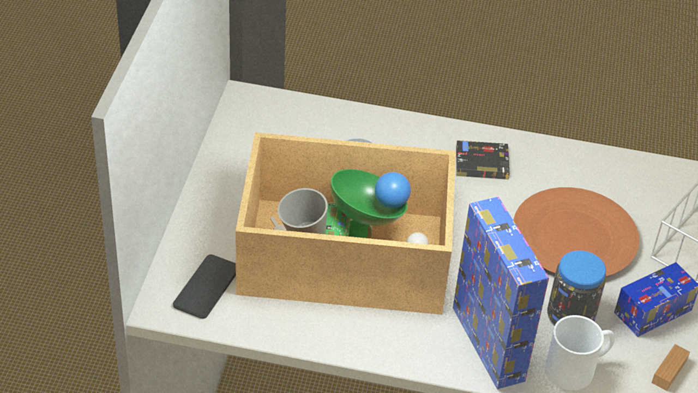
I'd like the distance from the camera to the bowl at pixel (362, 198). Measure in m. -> 2.6 m.
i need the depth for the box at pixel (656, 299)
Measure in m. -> 2.49 m.
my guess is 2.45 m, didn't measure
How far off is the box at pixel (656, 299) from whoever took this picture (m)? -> 2.49 m.
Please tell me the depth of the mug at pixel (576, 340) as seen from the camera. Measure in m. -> 2.45 m.
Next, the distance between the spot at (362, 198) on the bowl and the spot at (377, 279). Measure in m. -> 0.19 m.
